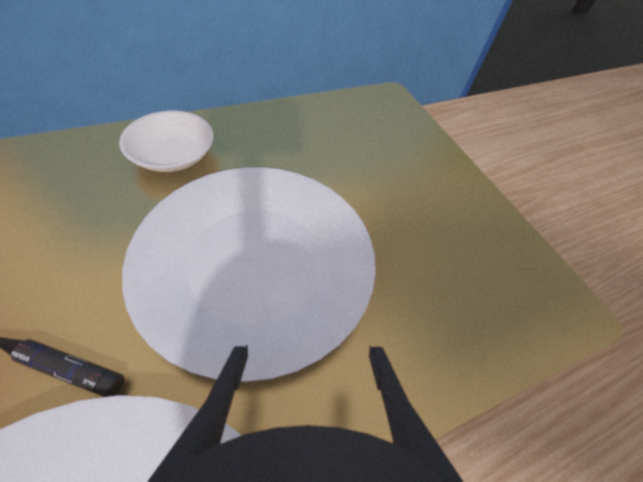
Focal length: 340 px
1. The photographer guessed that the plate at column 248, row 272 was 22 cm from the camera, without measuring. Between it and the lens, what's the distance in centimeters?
25.9 centimetres
